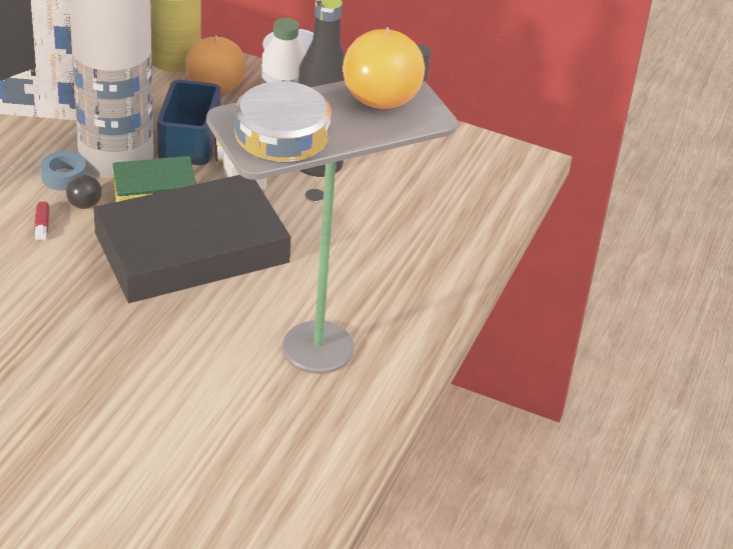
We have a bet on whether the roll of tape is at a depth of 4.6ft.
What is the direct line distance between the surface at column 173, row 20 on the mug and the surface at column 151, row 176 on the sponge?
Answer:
0.9ft.
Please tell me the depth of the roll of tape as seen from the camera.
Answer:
5.6ft.
